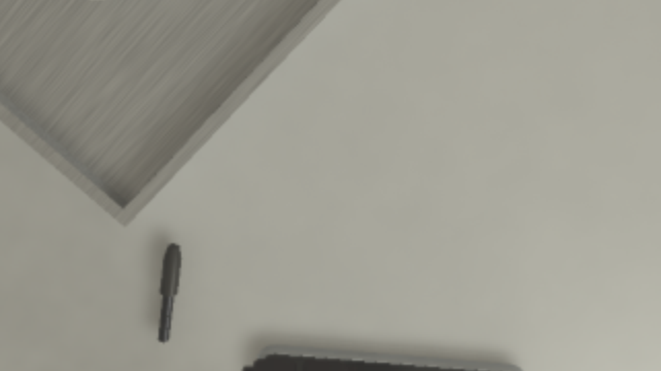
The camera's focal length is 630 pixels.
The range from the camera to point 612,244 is 14 in.
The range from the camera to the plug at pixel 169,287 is 13.4 in.
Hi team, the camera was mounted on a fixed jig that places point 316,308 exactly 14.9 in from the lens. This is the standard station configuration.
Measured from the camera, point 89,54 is 12.9 in away.
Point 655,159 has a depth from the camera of 14.3 in.
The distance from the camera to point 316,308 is 14.9 in.
